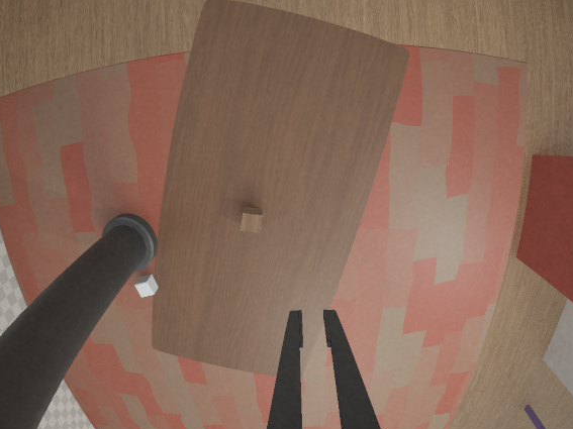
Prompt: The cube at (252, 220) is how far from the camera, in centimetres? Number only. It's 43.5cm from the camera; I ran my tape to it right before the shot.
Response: 43.5

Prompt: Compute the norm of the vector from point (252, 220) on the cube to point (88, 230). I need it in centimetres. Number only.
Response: 27.7

